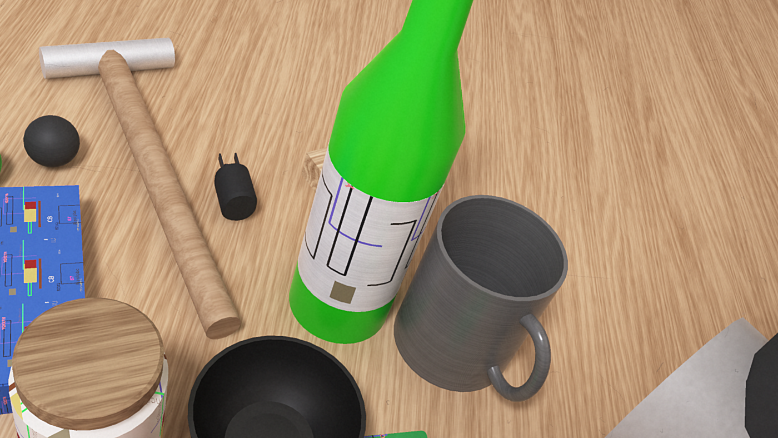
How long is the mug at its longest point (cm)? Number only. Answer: 14.1
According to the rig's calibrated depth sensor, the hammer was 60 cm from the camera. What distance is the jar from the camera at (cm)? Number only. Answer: 36.7
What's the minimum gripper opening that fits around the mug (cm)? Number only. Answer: 9.5
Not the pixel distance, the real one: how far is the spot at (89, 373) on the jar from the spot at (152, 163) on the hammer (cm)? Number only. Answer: 26.4
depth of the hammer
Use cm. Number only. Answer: 60
